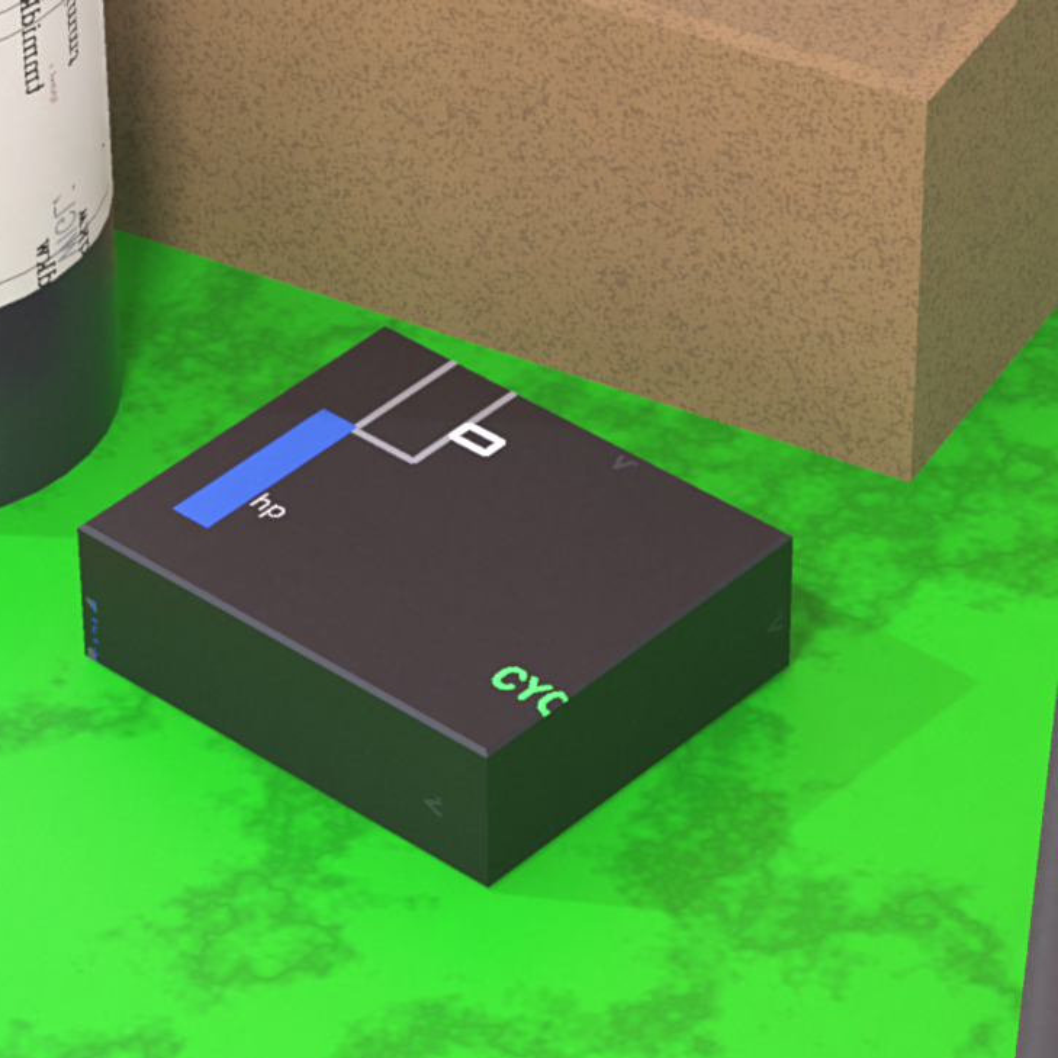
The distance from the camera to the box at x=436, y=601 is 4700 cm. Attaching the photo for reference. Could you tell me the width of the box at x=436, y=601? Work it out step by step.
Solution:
4700 cm can't be right, so I'll go by the picture.
Distance from the camera ≈ 99.8 cm
Edges: (190, 453), (687, 739)
Apparent span = sqrt((687 - 190)^2 + (739 - 453)^2) = 573 px
Focal length ≈ 6320 px
Real span = distance from the camera * apparent span / focal length = 99.8 * 573 / 6320 = 9.0 cm
